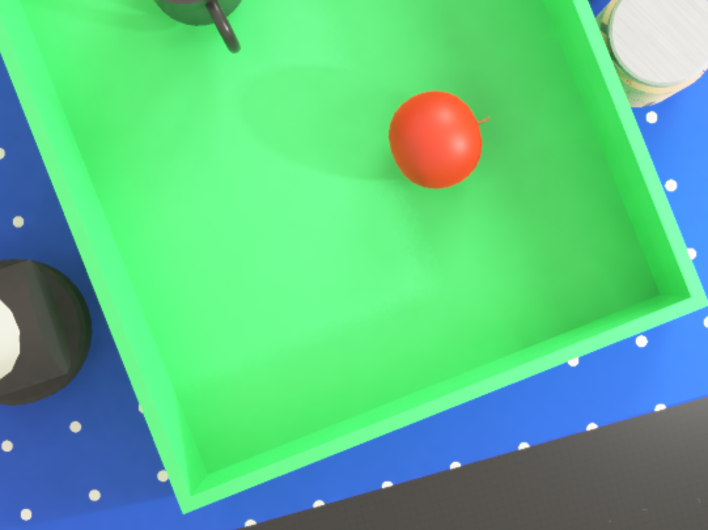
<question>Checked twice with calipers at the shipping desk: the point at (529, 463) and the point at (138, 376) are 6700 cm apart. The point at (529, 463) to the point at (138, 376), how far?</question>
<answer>6700 cm can't be right. It looks like about 89.6 cm.</answer>
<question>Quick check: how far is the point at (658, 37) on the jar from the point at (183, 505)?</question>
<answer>Approx. 47.2 cm.</answer>
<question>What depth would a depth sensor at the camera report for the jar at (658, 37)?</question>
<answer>Approx. 110.7 cm.</answer>
